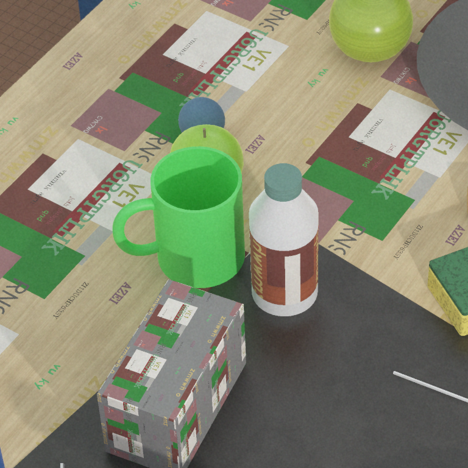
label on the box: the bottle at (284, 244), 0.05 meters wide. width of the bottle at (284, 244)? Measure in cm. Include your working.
Real size = 5.0 cm (given)
Answer: 5.0 cm
